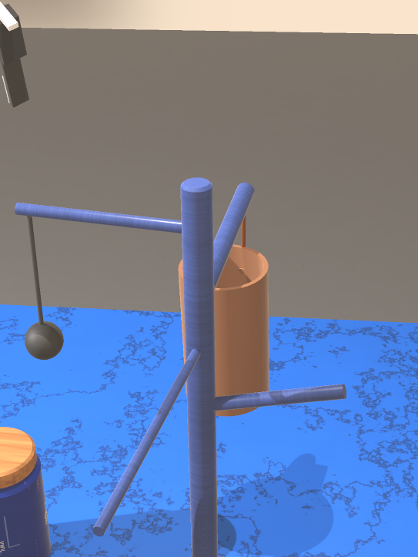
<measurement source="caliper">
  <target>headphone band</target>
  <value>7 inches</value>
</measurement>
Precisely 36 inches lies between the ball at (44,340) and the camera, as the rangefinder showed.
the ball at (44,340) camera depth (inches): 36
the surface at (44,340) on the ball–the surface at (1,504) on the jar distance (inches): 9
